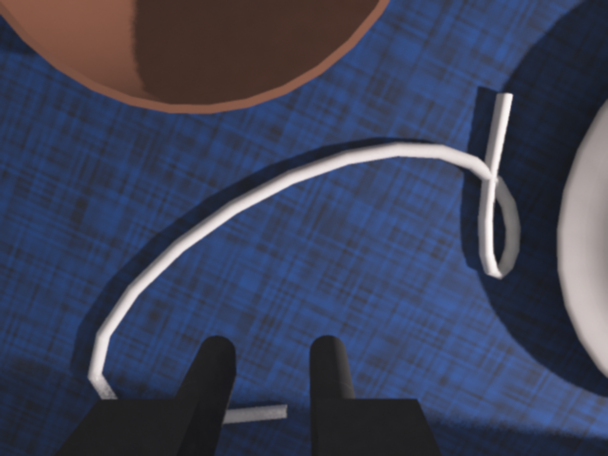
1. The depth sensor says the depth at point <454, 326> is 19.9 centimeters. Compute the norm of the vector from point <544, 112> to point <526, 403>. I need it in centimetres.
12.6
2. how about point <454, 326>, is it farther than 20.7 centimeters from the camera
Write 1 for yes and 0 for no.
0
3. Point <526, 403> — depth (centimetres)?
20.4
